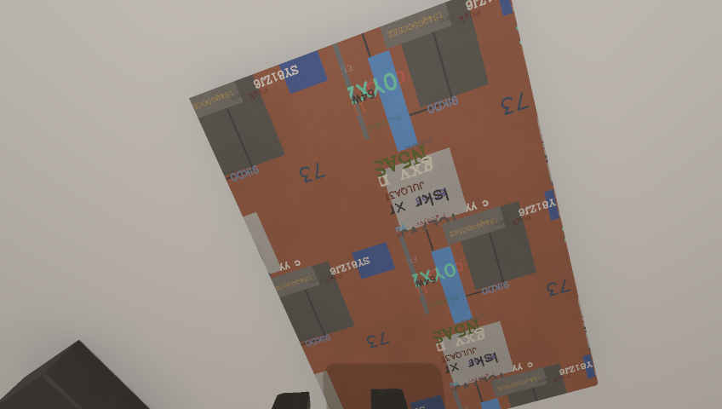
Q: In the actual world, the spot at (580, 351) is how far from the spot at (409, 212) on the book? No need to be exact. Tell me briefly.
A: ~13 centimetres
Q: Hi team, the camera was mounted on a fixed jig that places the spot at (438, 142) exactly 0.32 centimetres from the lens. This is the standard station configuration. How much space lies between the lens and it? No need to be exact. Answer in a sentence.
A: I think there's been a mix-up: it looks like 21 centimetres, not 0.32 centimetres.
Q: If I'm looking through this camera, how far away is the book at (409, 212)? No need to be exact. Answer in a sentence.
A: Its depth is about 22 centimetres.
